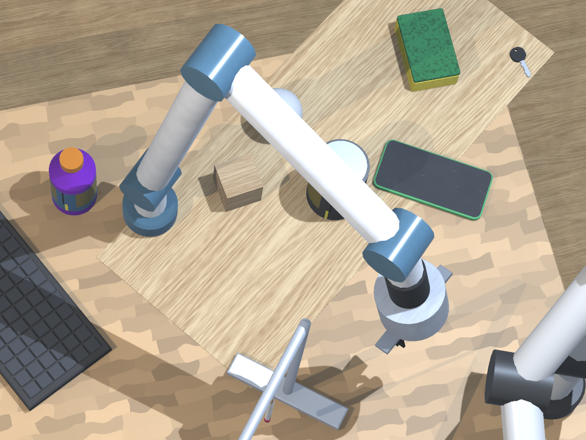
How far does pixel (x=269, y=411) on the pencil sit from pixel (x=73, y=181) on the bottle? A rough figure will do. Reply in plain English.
The Euclidean distance from pixel (x=73, y=181) on the bottle to pixel (x=269, y=411) on the pencil measures 0.4 metres.
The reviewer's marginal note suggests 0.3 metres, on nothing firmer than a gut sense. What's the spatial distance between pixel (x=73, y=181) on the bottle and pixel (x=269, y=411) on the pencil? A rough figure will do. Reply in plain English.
A straight line from pixel (x=73, y=181) on the bottle to pixel (x=269, y=411) on the pencil would be 0.4 metres long.
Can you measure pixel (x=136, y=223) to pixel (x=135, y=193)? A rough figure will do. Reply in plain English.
Going straight from pixel (x=136, y=223) to pixel (x=135, y=193) covers 0.1 metres.
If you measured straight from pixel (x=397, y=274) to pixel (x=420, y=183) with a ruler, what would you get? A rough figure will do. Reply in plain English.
A string stretched from pixel (x=397, y=274) to pixel (x=420, y=183) would measure 0.5 metres.
